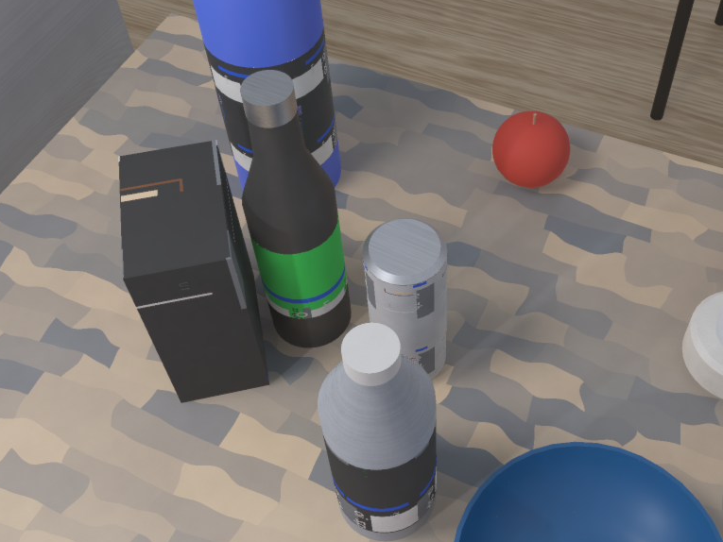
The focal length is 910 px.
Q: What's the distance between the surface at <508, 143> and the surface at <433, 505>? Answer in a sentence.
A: As the crow flies, the surface at <508, 143> to the surface at <433, 505> is 0.3 metres.
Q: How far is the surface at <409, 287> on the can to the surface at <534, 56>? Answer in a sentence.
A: The direct distance between the surface at <409, 287> on the can and the surface at <534, 56> works out to 1.65 metres.
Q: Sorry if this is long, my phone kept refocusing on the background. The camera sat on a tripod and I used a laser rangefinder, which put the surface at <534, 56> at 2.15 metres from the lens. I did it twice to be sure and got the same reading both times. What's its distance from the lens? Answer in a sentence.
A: The range from the camera to the surface at <534, 56> is 2.15 metres.
